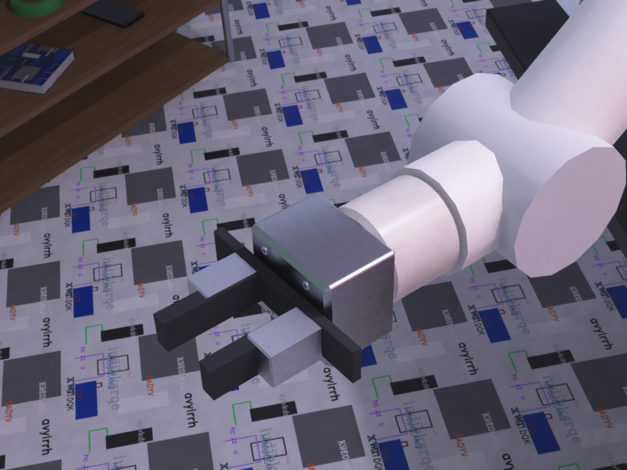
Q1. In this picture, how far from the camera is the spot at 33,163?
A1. 88 inches

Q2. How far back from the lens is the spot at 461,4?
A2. 104.1 inches

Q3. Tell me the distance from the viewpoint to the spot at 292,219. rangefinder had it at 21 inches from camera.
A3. 21 inches

